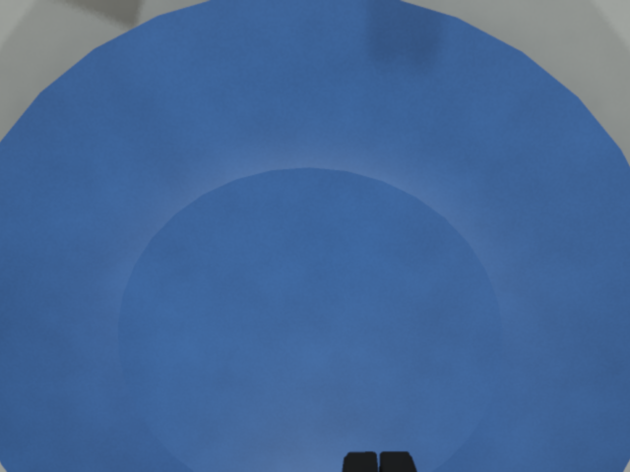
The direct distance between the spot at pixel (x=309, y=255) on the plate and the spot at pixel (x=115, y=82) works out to 0.077 meters.
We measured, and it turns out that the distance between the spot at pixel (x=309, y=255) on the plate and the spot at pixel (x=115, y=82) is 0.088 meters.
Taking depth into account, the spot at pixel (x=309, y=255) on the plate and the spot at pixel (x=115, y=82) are 0.088 meters apart.
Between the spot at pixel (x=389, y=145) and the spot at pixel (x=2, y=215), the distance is 0.136 meters.
